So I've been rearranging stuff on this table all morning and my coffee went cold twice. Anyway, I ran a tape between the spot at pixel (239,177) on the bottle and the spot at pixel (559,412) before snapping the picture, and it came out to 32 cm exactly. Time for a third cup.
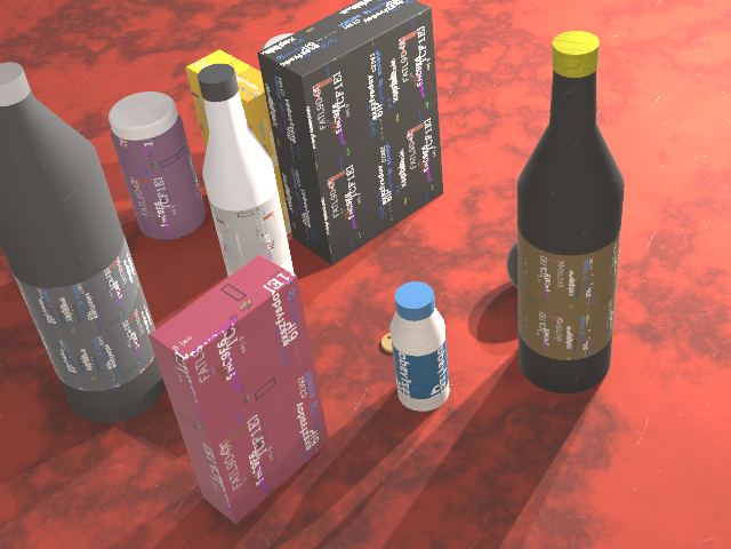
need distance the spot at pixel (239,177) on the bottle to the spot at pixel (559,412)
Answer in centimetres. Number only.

32

